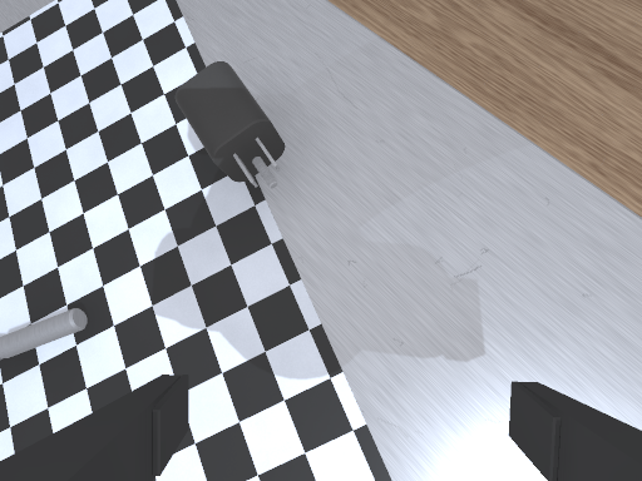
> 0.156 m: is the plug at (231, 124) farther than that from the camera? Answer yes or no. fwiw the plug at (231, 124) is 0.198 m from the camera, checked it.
Yes.
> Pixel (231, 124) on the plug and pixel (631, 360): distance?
About 0.21 m.
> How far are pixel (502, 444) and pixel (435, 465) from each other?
About 0.03 m.
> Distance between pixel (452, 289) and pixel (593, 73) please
About 1.291 m.
